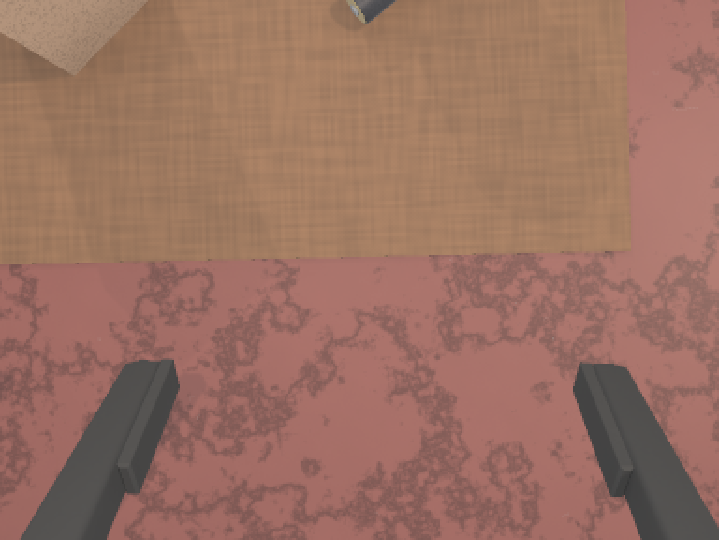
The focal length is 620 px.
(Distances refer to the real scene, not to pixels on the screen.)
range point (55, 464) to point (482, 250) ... 25.4 cm
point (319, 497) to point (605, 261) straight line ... 19.5 cm
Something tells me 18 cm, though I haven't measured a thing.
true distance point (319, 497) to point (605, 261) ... 19.5 cm
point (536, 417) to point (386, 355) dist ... 8.5 cm
